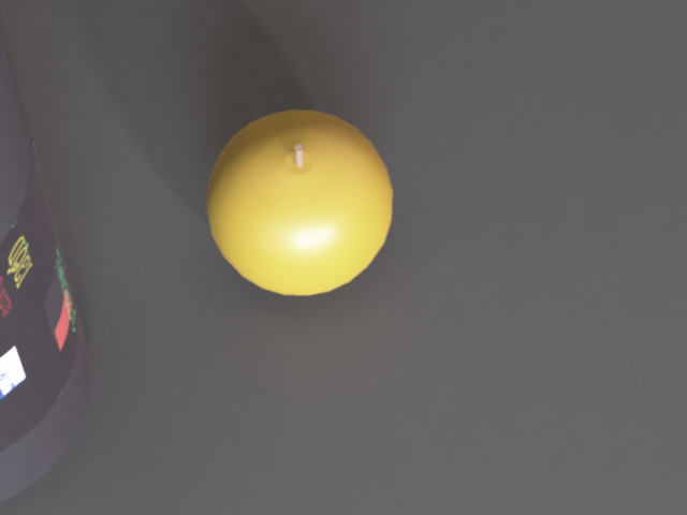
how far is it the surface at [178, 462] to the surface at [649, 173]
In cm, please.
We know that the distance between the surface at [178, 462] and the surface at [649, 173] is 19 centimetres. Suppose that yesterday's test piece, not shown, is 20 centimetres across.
19 cm
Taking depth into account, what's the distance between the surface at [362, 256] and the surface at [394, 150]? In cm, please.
6.5 cm
